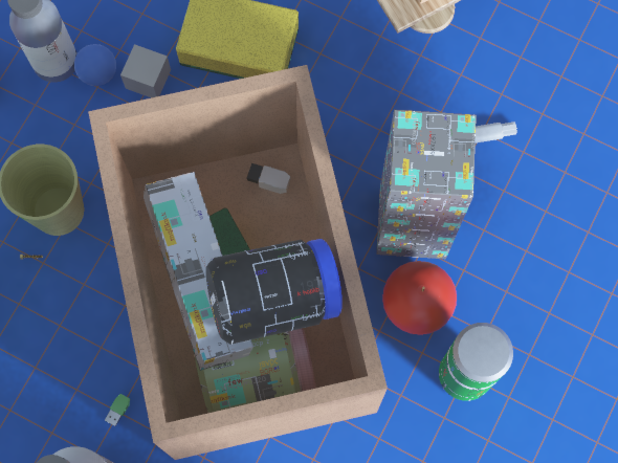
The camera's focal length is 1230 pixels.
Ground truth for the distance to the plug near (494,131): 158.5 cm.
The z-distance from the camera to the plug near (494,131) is 158.5 cm.
